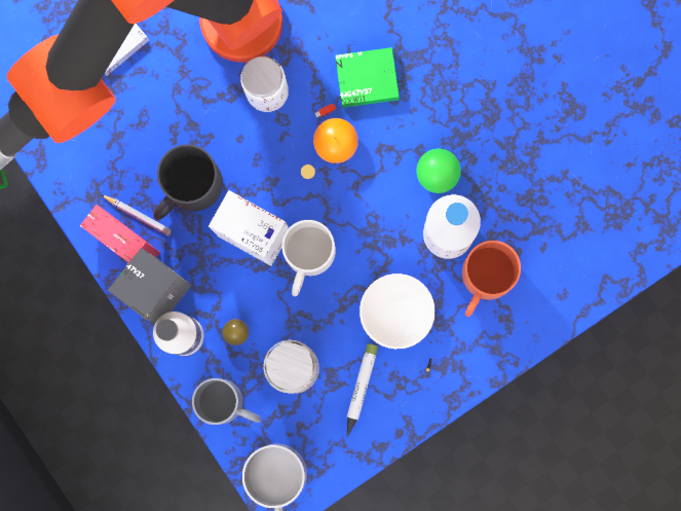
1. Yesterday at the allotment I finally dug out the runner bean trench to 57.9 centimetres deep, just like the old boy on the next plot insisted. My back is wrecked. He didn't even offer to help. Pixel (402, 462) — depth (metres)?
3.37 m
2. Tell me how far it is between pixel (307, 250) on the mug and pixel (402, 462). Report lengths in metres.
0.73 m
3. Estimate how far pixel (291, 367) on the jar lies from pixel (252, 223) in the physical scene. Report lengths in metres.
0.21 m
